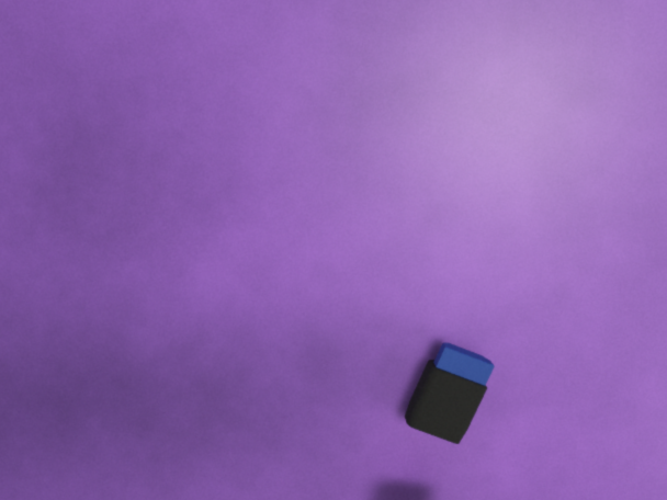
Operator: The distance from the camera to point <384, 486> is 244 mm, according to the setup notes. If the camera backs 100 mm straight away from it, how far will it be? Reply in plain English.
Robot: That would be 344 mm.
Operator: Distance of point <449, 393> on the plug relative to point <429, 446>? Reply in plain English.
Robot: I get 30 mm.
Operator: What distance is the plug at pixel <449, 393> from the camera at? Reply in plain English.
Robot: That's 225 mm.
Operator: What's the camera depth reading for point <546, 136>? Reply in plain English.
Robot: Depth: 219 mm.
